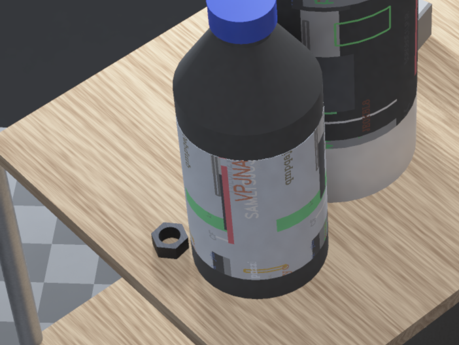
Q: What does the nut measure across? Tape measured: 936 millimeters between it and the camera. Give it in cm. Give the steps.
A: Depth: about 93.6 cm (from the question)
Endpoints: (154, 247), (185, 233)
Size in pixels = sqrt((185 - 154)^2 + (247 - 233)^2) = 34 px
Focal length: about 1910 px
Physical size = depth * size in pixels / focal length = 93.6 * 34 / 1910 = 1.7 cm
